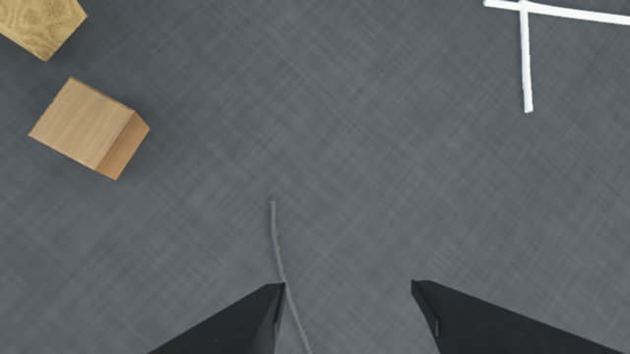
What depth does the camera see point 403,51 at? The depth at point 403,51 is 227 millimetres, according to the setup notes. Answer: 227 millimetres.
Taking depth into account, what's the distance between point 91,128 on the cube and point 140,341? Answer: About 98 millimetres.
